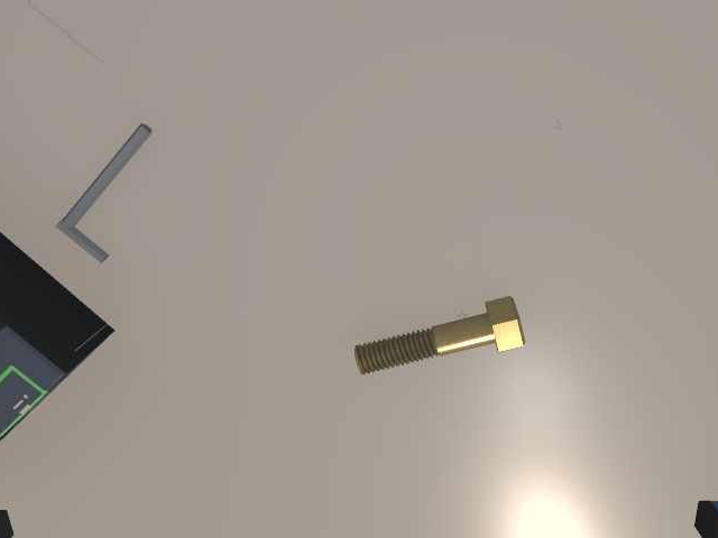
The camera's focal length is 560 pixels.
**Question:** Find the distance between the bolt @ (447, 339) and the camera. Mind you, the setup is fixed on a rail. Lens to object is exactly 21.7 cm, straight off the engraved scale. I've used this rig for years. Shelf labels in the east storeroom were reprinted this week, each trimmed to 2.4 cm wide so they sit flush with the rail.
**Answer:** In camera coordinates, the bolt @ (447, 339) has a depth of 21.7 cm.

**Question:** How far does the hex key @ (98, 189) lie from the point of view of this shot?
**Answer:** In camera coordinates, the hex key @ (98, 189) has a depth of 22.1 cm.

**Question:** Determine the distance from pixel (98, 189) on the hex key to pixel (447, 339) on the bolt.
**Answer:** Measured in 3D, the distance from pixel (98, 189) on the hex key to pixel (447, 339) on the bolt is 14.4 cm.

